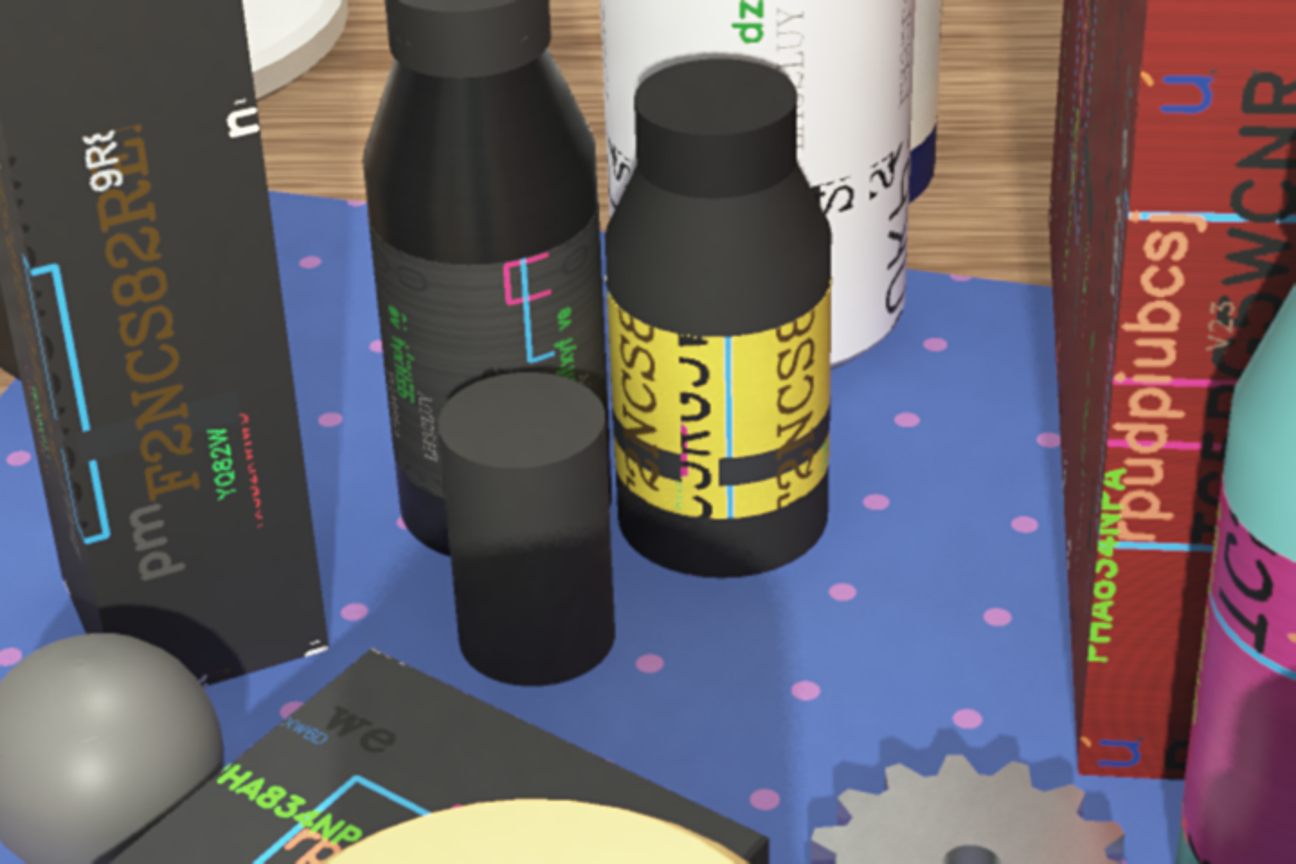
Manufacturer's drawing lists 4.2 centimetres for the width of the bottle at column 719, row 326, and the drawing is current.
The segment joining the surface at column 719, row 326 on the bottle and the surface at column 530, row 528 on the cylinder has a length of 5.2 centimetres.
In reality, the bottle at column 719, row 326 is 4.2 centimetres wide.
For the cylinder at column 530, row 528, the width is 3 centimetres.
